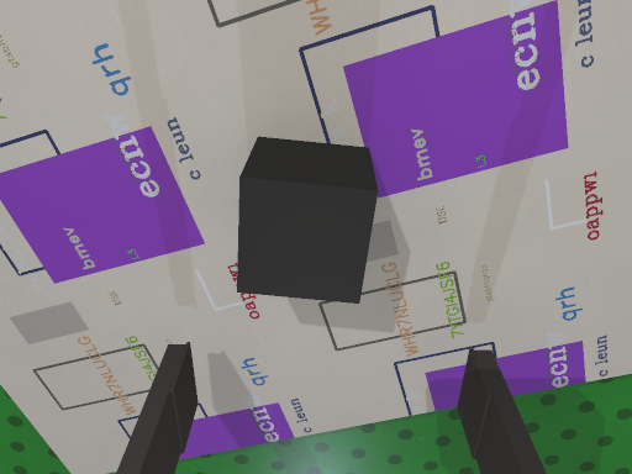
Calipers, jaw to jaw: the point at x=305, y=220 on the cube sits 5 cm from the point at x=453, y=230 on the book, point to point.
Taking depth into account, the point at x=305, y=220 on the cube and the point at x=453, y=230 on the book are 5 cm apart.
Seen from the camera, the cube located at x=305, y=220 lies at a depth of 10 cm.
